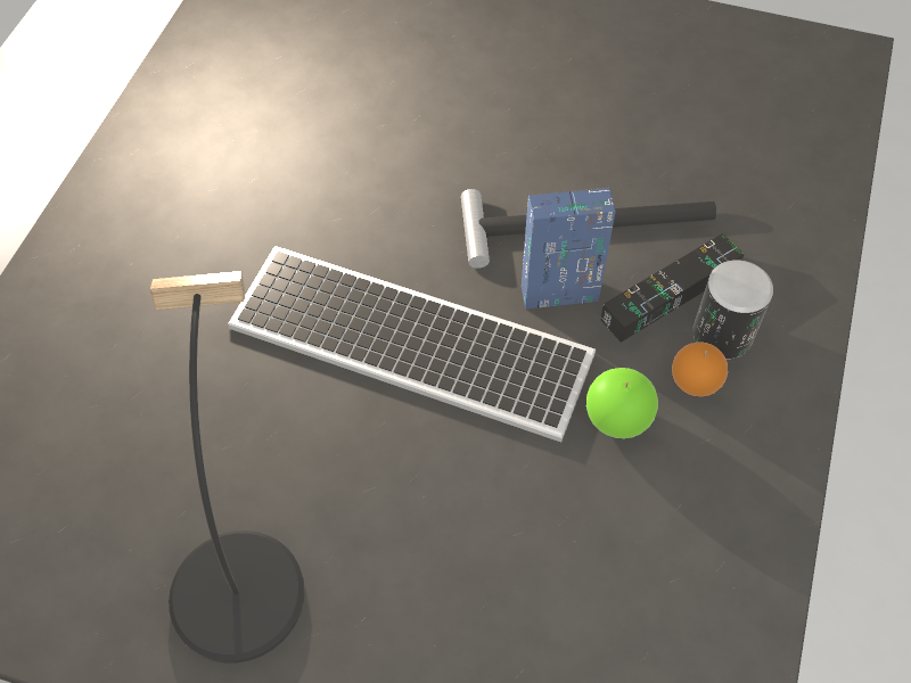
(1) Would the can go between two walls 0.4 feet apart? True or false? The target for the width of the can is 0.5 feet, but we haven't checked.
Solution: True
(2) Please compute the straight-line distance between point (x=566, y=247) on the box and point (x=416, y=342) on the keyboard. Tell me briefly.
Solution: Close to 0.7 feet.
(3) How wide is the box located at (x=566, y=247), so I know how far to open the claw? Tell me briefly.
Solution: 0.3 feet
